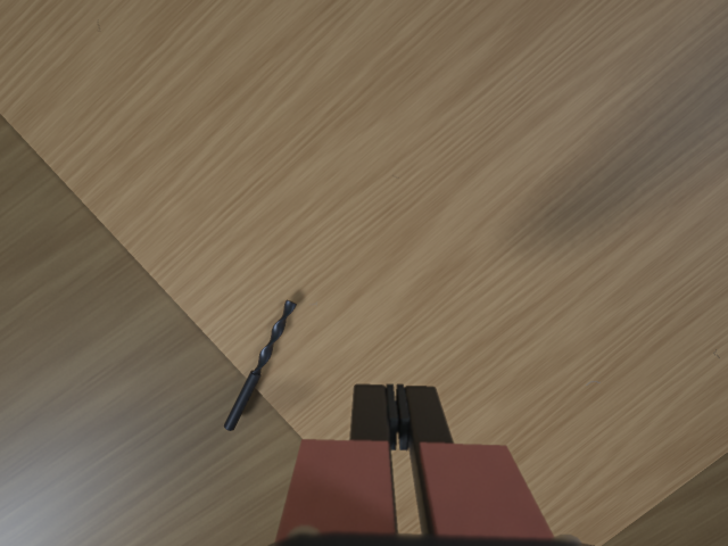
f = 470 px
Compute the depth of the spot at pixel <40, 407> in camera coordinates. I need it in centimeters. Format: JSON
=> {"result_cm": 19.6}
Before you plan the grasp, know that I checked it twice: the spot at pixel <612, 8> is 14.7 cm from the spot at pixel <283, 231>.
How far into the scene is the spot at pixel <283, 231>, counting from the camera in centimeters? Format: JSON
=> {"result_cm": 18.4}
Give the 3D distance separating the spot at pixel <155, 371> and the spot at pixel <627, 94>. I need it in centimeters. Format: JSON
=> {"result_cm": 21.4}
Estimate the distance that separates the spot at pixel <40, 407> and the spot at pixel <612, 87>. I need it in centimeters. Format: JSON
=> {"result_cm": 26.1}
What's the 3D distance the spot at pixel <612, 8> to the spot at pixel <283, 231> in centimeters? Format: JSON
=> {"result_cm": 14.7}
